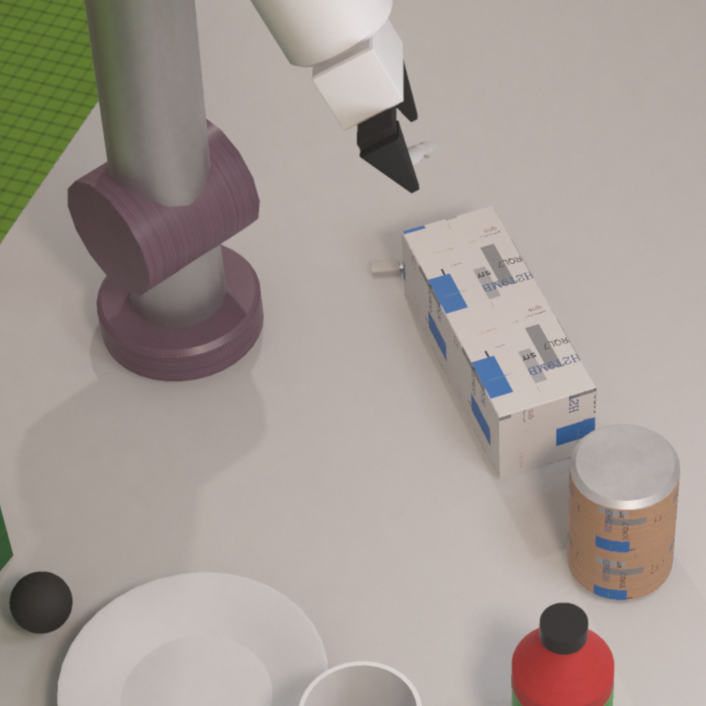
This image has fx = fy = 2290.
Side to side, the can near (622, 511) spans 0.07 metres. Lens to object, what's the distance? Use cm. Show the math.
Real size = 7.0 cm, as given
Endpoints: (568, 511), (675, 513)
Size in pixels = sqrt((675 - 568)**2 + (513 - 511)**2) = 107 px
Depth = focal length * real size / size in pixels = 2290 * 7.0 / 107 = 149.8 cm
